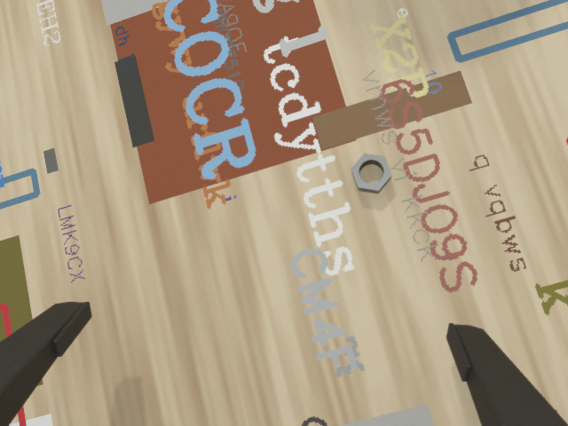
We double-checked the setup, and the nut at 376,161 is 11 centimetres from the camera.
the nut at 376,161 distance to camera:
11 centimetres.
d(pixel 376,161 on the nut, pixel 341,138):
1.2 centimetres.
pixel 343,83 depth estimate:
11.8 centimetres.
